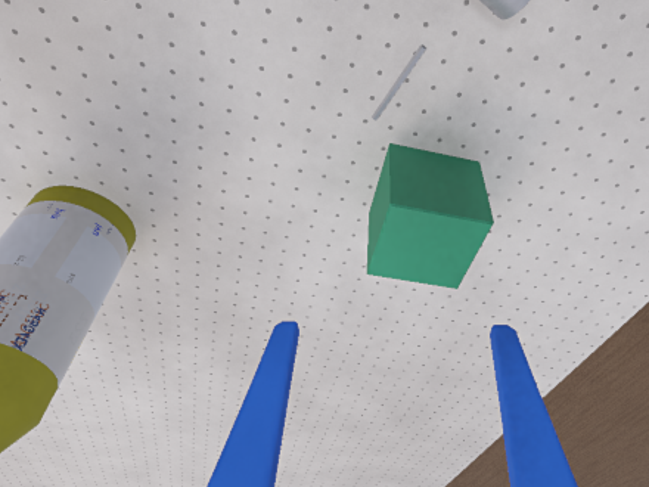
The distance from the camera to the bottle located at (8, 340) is 25 centimetres.
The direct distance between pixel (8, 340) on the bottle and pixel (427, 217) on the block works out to 21 centimetres.
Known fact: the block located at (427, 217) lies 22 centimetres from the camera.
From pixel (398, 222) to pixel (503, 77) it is 9 centimetres.
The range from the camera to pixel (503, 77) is 22 centimetres.
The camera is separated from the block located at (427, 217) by 22 centimetres.
